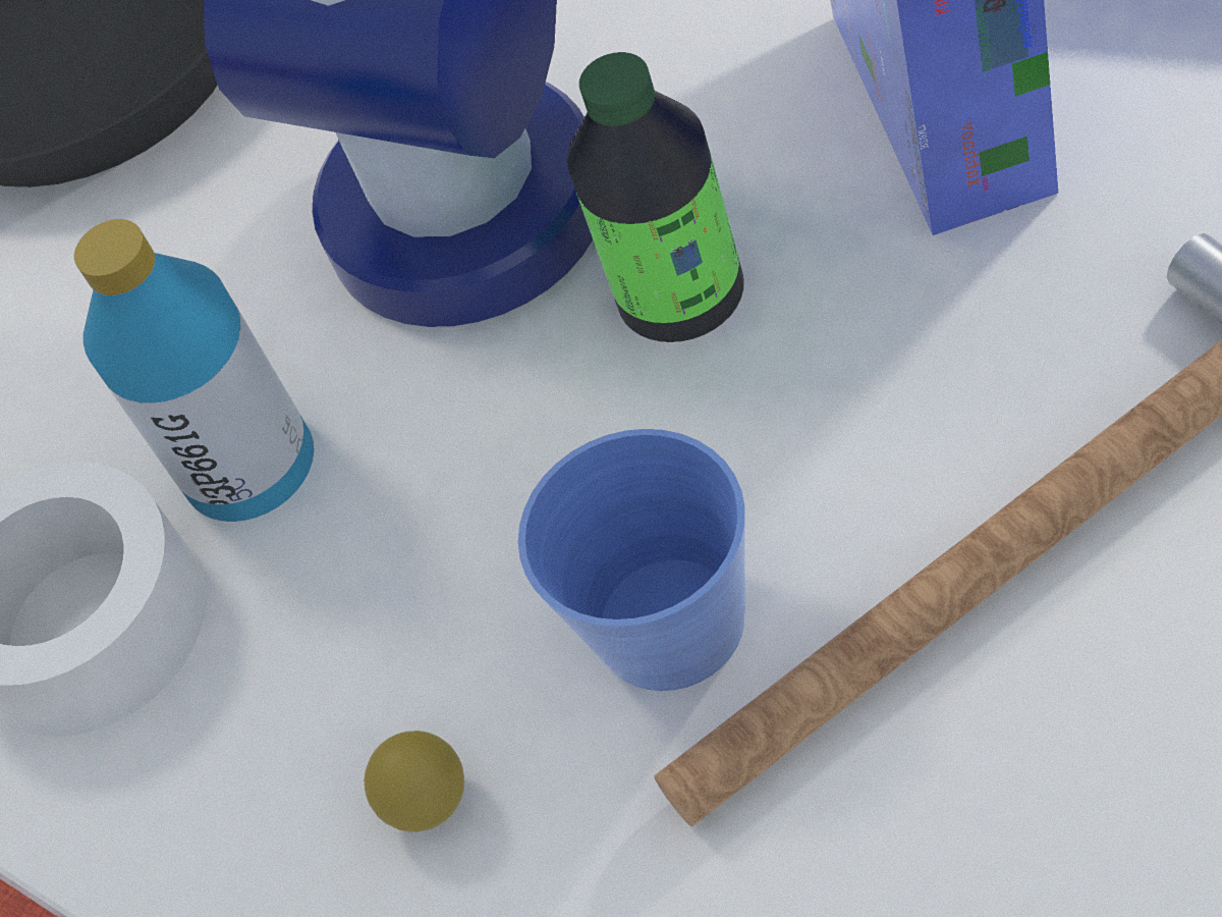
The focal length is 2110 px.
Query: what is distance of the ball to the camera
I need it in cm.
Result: approximately 83.4 cm
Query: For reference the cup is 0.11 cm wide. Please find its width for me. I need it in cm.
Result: 0.11 cm can't be right. It looks like about 8.8 cm.
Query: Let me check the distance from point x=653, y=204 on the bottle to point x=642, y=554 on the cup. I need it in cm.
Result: approximately 15 cm
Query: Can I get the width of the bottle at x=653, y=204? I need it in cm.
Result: approximately 6 cm
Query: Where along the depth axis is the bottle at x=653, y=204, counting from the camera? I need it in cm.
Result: approximately 89.9 cm
